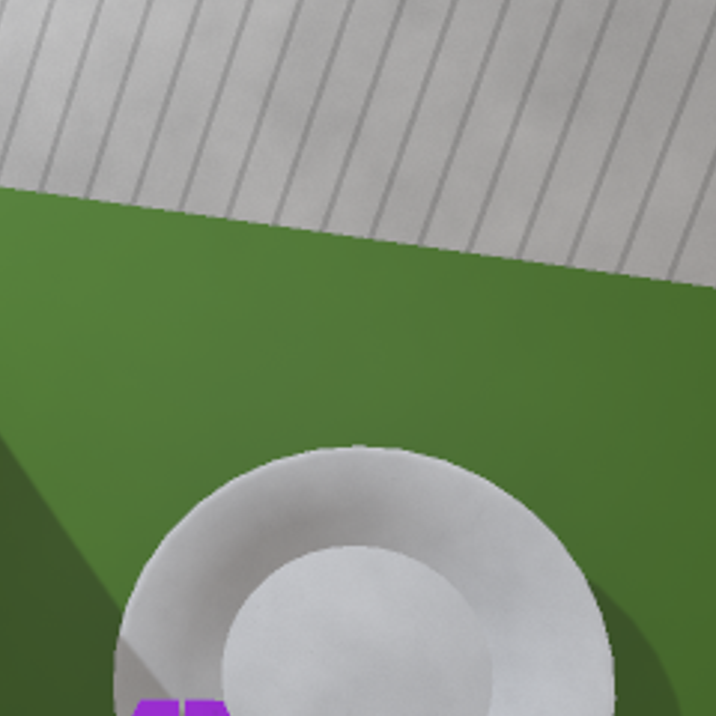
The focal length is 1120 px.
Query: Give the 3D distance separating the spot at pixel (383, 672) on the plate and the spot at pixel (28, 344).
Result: roughly 16.9 cm
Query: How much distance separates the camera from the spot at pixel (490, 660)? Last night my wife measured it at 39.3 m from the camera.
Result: It looks closer to 39.3 cm, so I'd double-check that 39.3 m.
